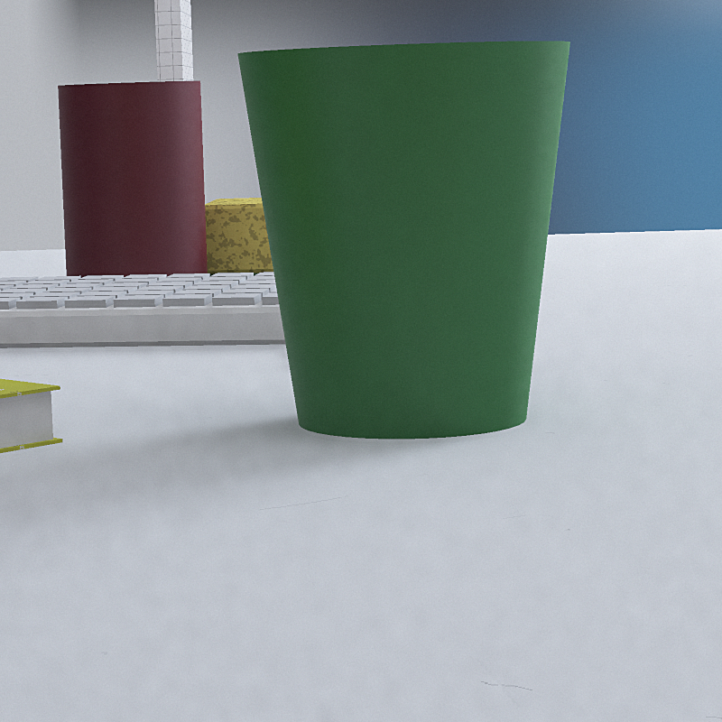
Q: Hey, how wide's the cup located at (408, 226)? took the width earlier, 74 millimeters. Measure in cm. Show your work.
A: Actual span = 7.4 cm (from the question)
Answer: 7.4 cm
